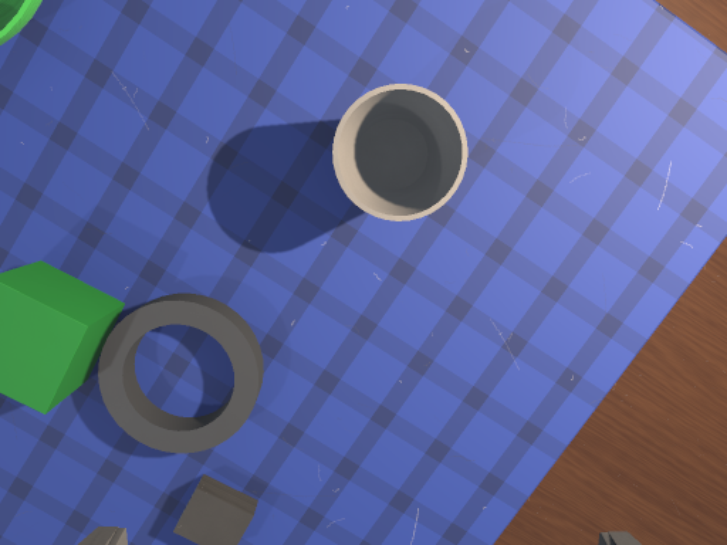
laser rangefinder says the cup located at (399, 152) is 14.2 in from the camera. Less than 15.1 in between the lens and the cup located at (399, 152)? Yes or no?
yes
